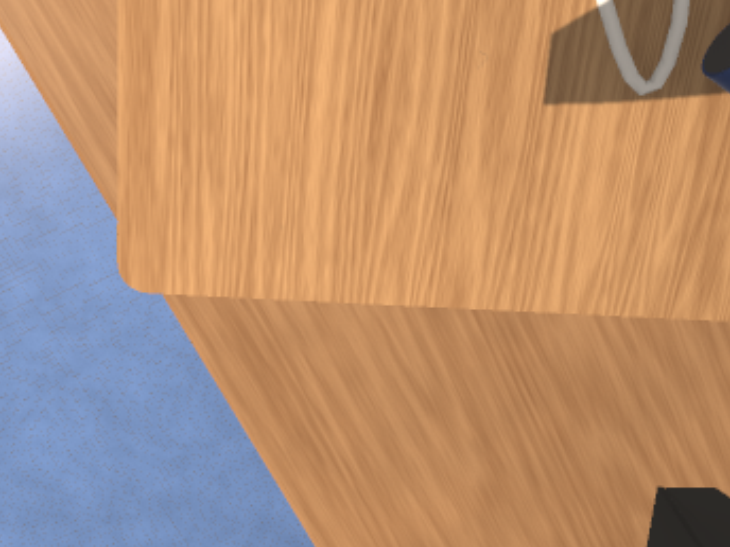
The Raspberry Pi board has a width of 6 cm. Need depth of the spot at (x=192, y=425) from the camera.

Roughly 127.2 cm

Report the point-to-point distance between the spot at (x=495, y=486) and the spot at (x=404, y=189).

Roughly 11.3 cm

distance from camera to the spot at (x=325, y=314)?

Roughly 28.5 cm

